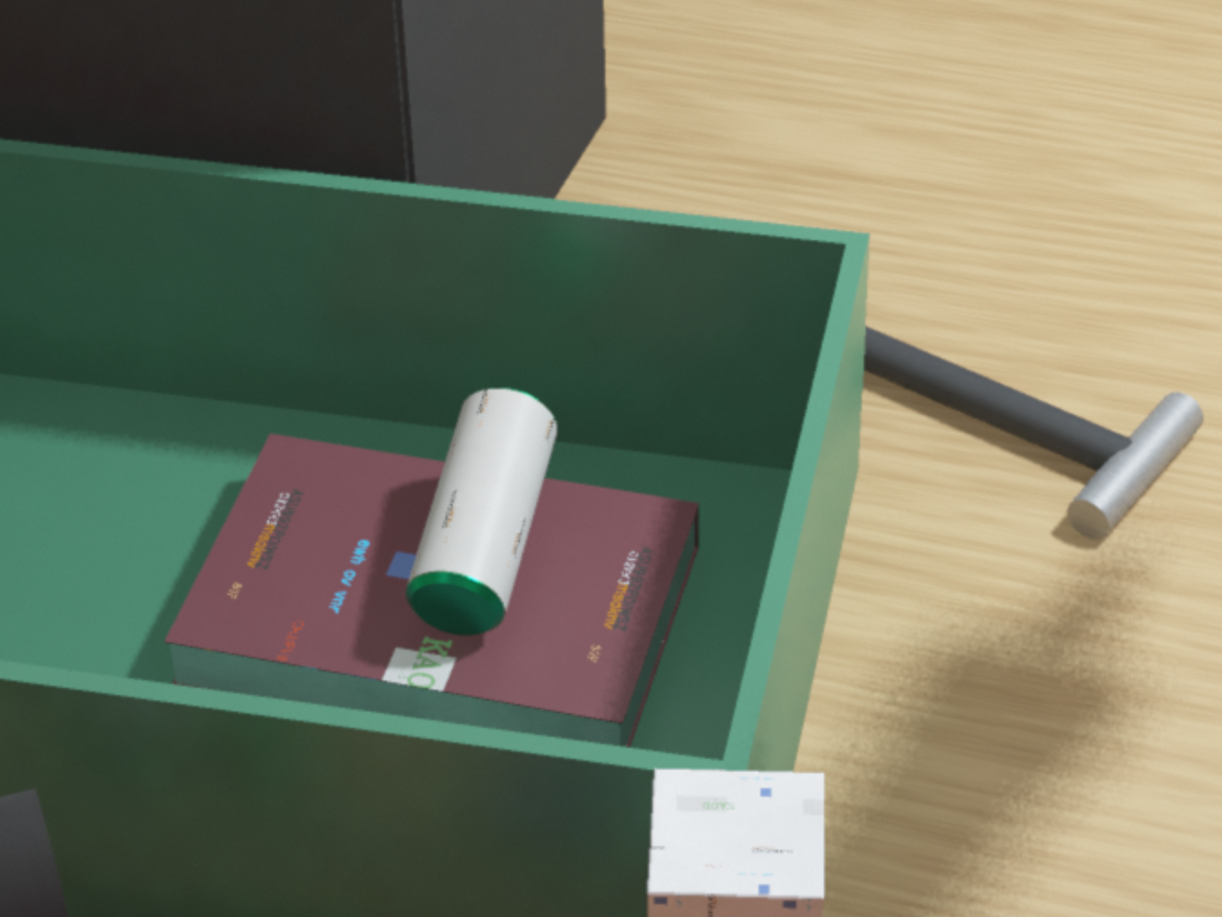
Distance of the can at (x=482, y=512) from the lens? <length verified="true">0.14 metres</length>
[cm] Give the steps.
Physical span ≈ 14.0 cm (given)
Opposite edges: (446, 632), (516, 389)
Apparent span = √((516 − 446)² + (632 − 389)²) = 253 px
Focal length ≈ 3100 px
Depth = focal length × physical span / apparent span = 3100 × 14.0 / 253 = 171.5 cm
